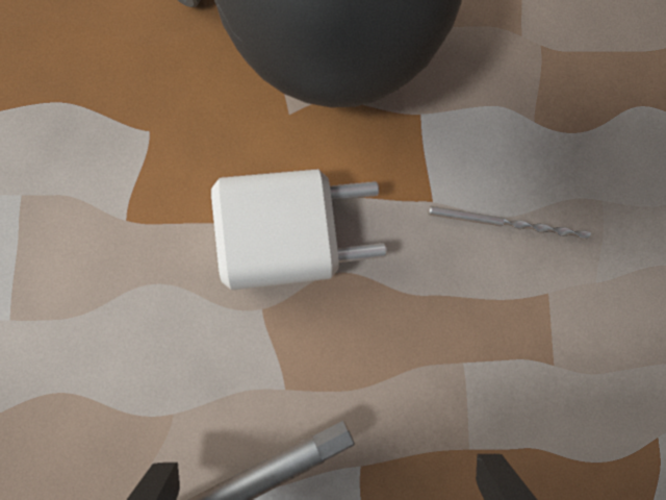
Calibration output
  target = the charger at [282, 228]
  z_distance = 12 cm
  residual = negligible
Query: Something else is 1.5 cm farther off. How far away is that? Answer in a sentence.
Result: That comes to 13.5 cm.
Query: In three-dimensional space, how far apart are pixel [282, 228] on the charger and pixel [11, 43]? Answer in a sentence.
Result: The segment joining pixel [282, 228] on the charger and pixel [11, 43] has a length of 11 cm.
